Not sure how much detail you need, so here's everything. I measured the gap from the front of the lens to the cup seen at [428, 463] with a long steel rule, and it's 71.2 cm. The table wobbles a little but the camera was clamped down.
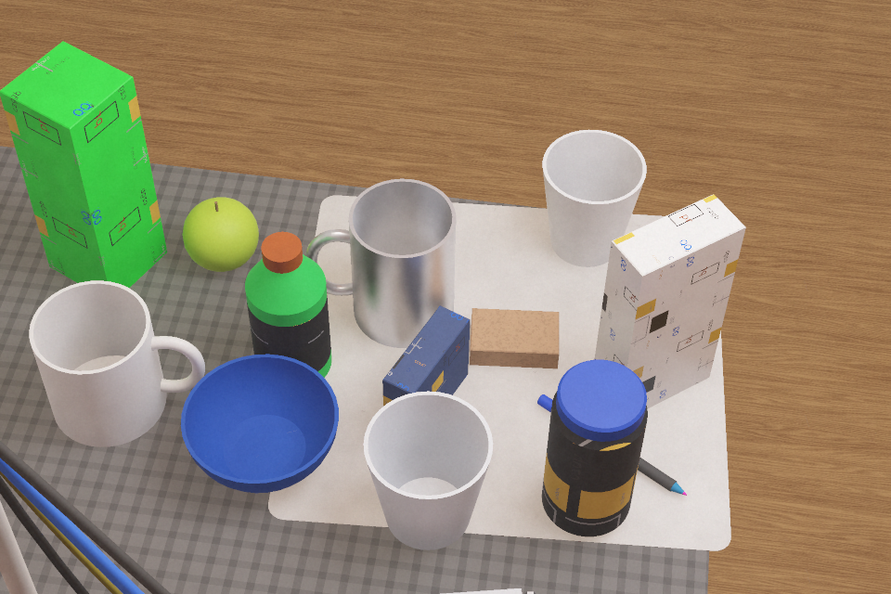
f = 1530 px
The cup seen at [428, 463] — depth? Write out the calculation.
Depth ≈ 71.2 cm (as stated)
So the depth is 71.2 cm.
